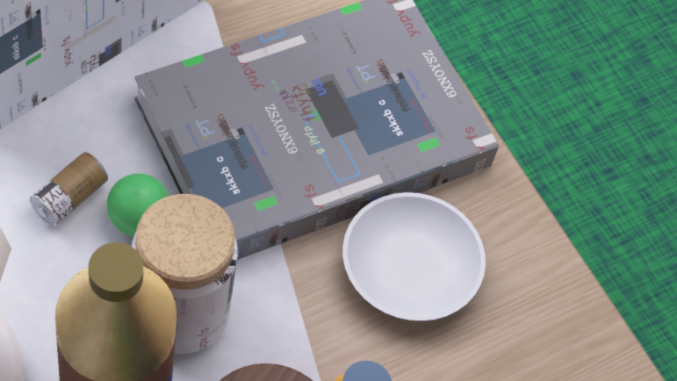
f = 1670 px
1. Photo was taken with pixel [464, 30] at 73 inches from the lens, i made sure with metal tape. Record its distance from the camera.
73 inches
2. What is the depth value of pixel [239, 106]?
37.6 inches
